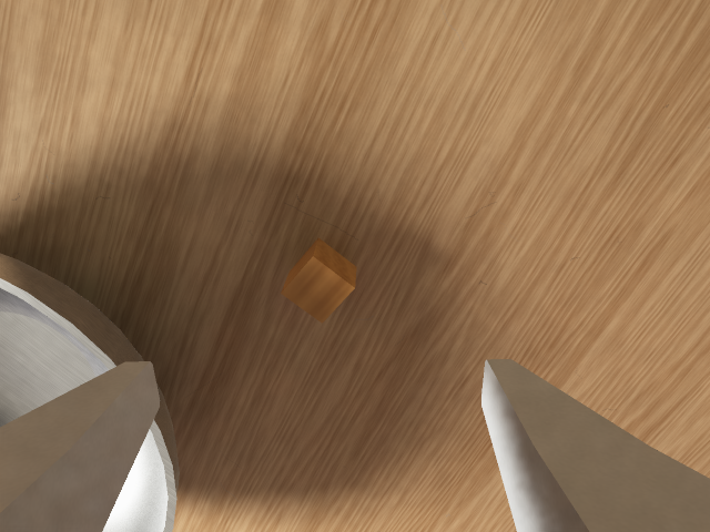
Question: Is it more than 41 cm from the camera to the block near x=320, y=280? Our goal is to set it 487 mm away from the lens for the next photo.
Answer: No

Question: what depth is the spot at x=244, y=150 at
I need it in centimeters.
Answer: 17.5 cm

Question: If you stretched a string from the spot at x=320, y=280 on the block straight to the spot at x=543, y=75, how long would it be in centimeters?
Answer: 10 cm

